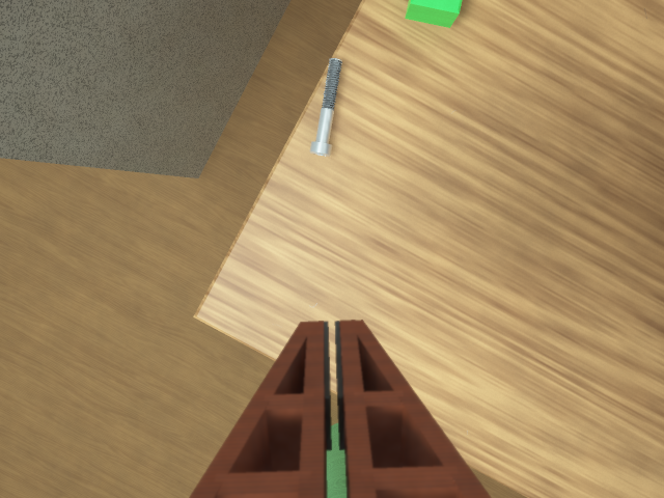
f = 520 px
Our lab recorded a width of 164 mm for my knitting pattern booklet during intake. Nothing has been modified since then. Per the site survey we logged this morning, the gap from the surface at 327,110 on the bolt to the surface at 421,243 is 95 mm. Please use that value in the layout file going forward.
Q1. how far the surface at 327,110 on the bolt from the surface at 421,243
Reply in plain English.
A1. I get 95 mm.

